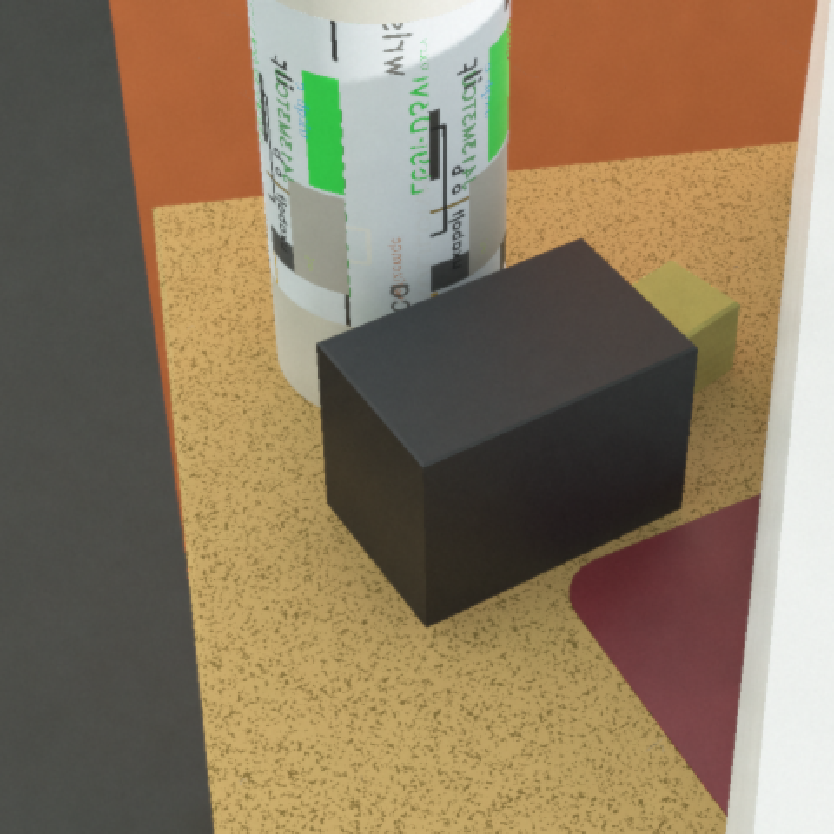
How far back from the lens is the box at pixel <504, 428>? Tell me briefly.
The range from the camera to the box at pixel <504, 428> is 56.3 cm.
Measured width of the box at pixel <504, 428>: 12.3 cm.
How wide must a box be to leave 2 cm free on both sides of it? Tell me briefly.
Going by the figure you gave, it's 16.3 cm.
